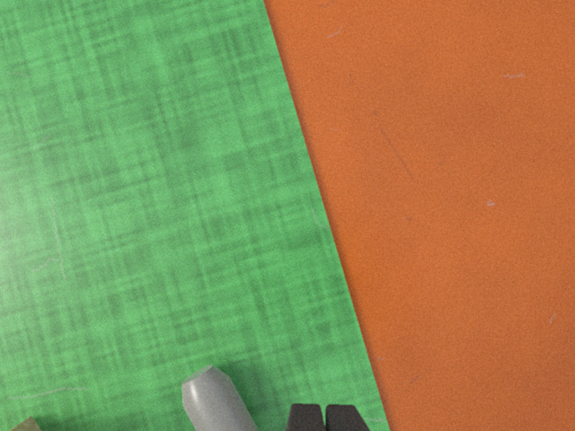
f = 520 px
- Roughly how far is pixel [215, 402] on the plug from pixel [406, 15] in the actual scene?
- 16 cm
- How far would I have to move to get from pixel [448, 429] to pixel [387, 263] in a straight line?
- 6.7 cm
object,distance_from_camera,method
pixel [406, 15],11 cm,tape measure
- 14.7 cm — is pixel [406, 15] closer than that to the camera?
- Yes
